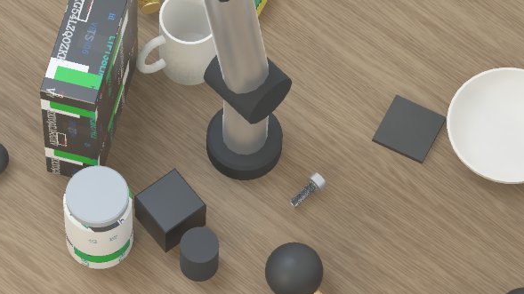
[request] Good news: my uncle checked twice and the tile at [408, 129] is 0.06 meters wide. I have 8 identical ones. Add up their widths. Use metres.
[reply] 0.48 meters
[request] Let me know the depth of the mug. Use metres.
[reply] 3.23 meters
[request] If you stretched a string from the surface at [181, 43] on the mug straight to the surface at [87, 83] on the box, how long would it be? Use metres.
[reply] 0.17 meters
